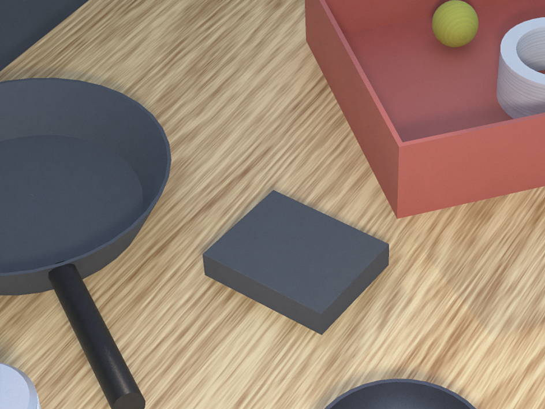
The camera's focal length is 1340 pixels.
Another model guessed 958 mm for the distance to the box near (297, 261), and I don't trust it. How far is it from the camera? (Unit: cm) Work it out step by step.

True size ≈ 11.5 cm
Edge pixels: (233, 226), (361, 293)
Apparent size = √((361 − 233)² + (293 − 226)²) = 144 px
Distance = focal length × true size ÷ apparent size = 1340 × 11.5 ÷ 144 = 107.0 cm
